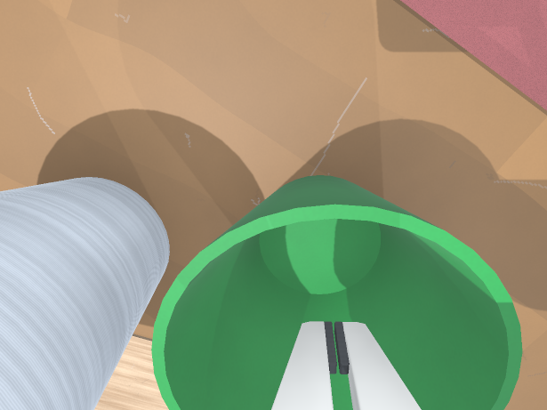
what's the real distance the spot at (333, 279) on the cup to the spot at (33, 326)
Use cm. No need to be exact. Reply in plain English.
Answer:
I get 11 centimeters.
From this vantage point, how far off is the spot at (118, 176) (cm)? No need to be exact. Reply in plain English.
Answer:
It's roughly 15 centimeters from the lens.
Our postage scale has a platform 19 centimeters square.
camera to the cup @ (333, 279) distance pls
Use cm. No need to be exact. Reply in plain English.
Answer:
Roughly 15 centimeters from the viewpoint.
